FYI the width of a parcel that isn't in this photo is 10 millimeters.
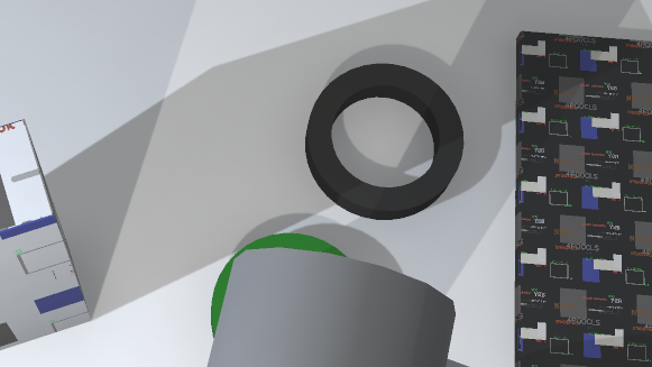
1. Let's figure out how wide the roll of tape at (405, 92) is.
109 millimeters
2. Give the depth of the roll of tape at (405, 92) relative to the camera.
963 millimeters
